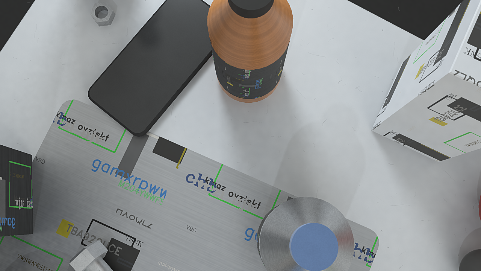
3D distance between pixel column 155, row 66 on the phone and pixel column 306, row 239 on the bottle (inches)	9.3
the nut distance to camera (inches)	19.4
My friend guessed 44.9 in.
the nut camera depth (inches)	19.4
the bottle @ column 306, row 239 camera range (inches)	12.9
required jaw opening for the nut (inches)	0.8
